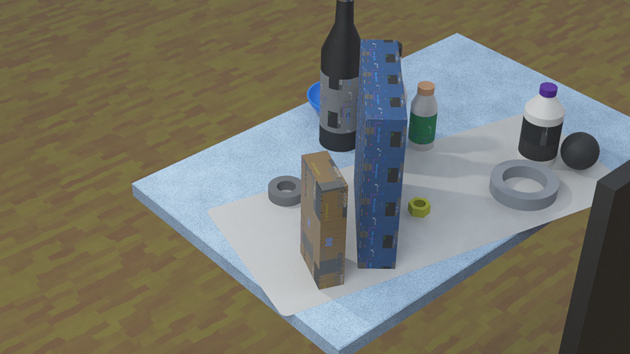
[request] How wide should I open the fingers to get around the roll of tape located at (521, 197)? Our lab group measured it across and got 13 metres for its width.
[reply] It looks closer to 0.11 metres, so I'd double-check that 13 metres.
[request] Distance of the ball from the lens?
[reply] 1.75 metres.
